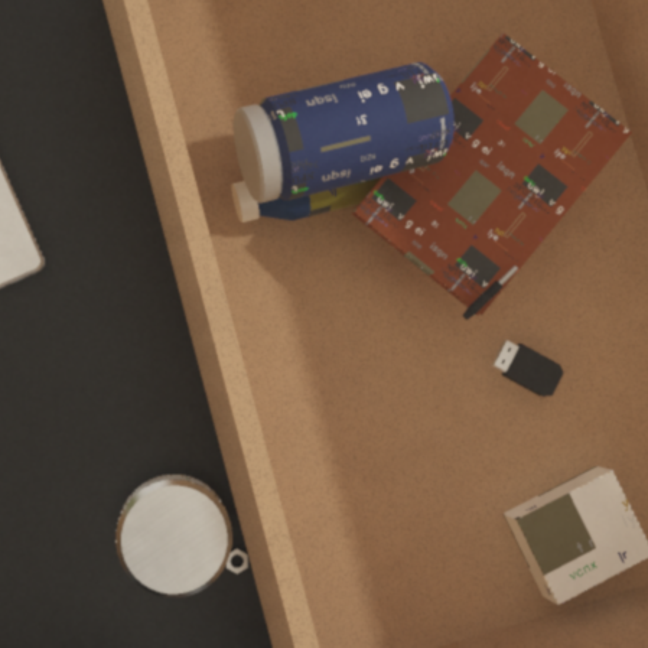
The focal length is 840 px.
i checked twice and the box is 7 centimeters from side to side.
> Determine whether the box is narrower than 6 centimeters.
nope
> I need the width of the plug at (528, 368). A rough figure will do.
2 centimeters
